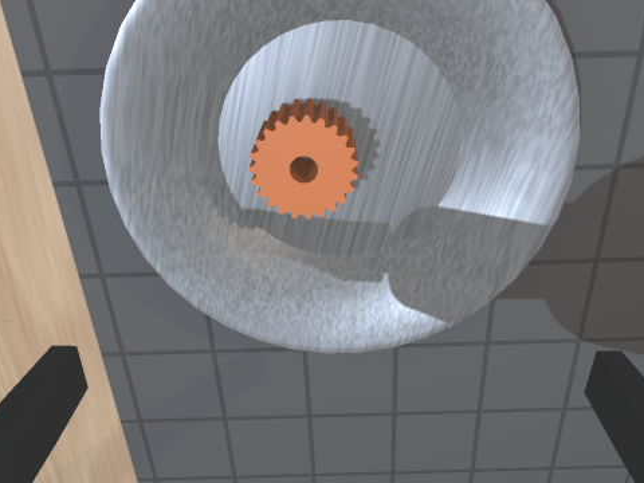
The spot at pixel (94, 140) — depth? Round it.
18 cm.
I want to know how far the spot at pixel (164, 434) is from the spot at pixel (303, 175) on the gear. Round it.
14 cm.
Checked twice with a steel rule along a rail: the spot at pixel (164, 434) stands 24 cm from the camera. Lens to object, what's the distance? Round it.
24 cm.
